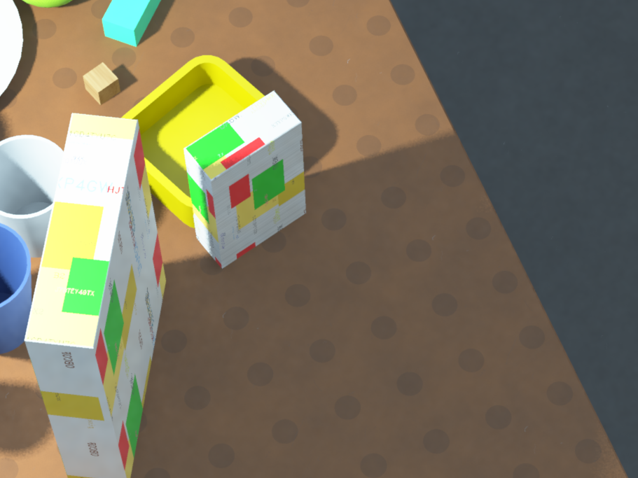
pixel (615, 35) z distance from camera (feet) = 10.3
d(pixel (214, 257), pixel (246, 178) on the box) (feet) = 0.4
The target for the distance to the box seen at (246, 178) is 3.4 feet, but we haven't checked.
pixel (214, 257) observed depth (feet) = 6.8
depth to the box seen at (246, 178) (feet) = 6.5
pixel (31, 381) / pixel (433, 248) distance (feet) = 1.2
